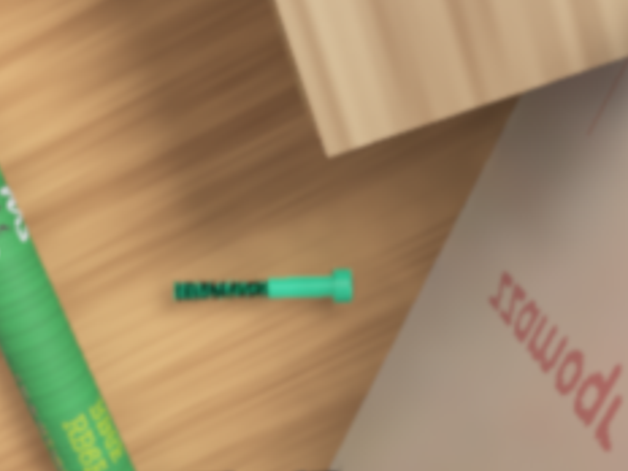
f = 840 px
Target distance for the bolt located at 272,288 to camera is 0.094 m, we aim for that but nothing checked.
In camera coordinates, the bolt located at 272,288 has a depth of 0.151 m.
